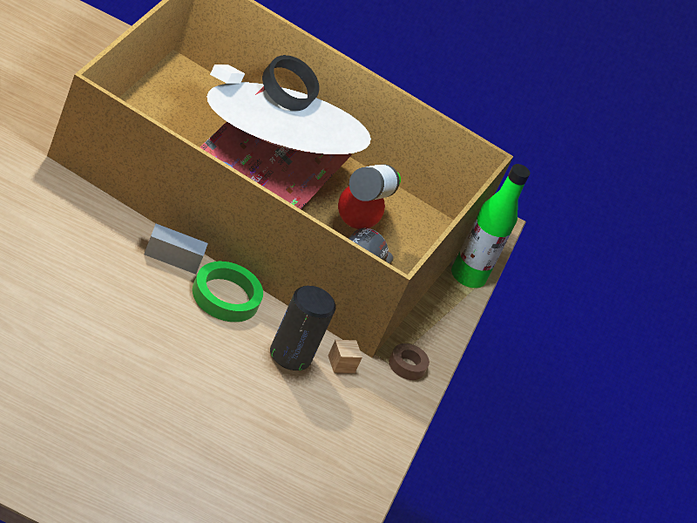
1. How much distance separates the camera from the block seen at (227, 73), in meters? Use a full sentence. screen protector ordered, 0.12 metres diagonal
In camera coordinates, the block seen at (227, 73) has a depth of 4.09 metres.
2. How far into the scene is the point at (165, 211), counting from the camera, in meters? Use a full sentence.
In camera coordinates, the point at (165, 211) has a depth of 3.99 metres.
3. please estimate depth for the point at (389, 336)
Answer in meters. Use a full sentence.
Along the camera's viewing axis, the point at (389, 336) is 4 metres out.
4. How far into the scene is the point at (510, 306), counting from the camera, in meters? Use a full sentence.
The depth of the point at (510, 306) is 5.58 metres.
